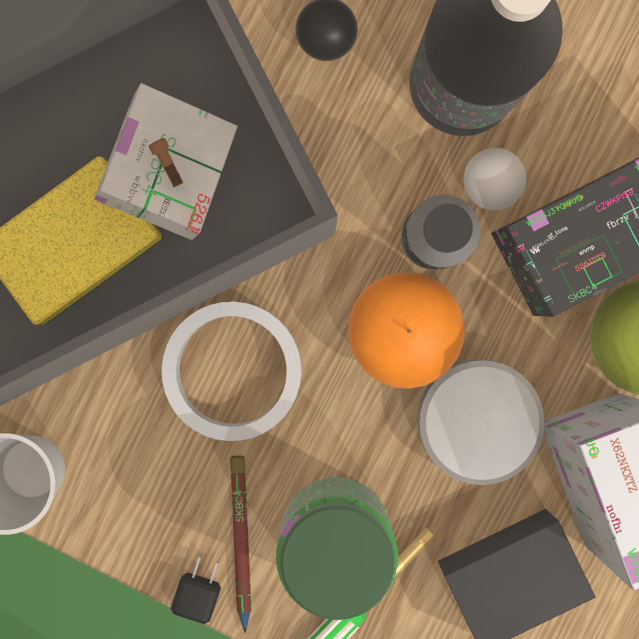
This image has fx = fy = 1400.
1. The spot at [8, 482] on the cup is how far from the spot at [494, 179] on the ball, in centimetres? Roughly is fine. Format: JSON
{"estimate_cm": 40}
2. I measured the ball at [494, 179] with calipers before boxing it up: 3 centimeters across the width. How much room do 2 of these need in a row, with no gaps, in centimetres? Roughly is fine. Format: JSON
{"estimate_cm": 6}
